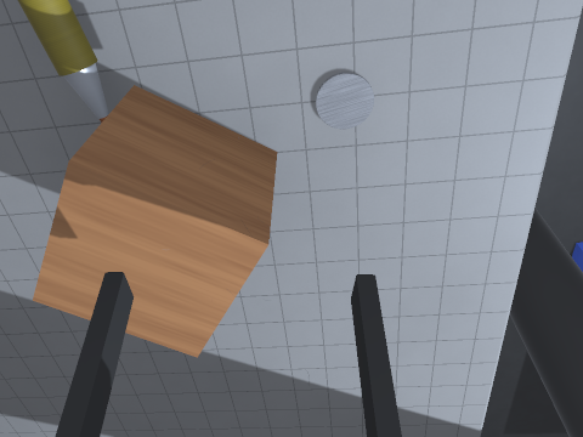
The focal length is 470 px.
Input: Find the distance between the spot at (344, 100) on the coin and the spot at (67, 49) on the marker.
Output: 0.1 m
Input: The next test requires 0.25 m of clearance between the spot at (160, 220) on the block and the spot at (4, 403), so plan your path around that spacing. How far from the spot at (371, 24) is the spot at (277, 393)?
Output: 0.221 m
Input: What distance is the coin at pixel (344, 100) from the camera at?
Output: 0.179 m
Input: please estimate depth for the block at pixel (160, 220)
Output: 0.139 m
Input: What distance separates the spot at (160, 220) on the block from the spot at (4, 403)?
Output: 0.26 m
